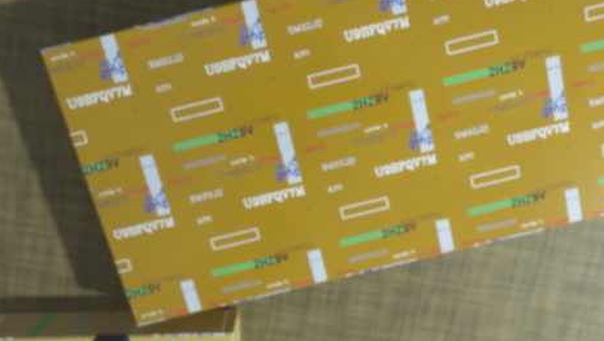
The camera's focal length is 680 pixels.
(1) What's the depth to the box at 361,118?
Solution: About 255 mm from the camera.
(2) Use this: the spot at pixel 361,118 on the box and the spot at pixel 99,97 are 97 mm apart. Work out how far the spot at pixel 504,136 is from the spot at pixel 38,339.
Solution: It comes to 202 mm.
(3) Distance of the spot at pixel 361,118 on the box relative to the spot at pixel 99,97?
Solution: I get 97 mm.
